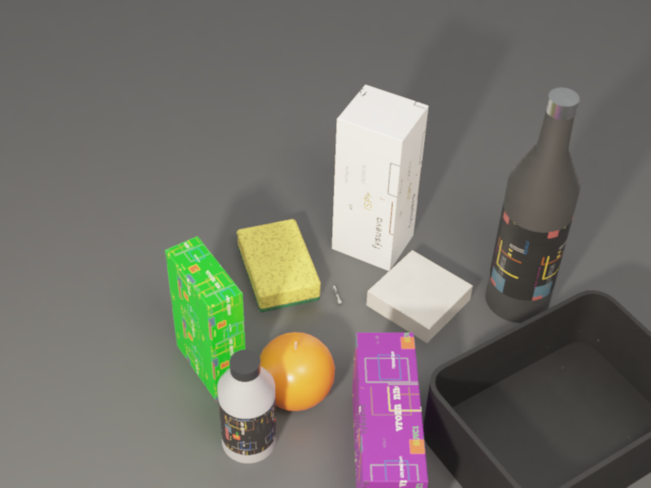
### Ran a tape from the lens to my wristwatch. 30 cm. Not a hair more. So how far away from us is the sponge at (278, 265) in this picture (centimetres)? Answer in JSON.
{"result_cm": 124.3}

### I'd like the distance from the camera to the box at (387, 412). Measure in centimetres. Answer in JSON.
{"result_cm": 101.7}

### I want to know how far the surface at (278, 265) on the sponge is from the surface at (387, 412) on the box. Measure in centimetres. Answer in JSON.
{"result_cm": 28.8}

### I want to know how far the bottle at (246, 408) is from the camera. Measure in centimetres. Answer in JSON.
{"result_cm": 102.3}

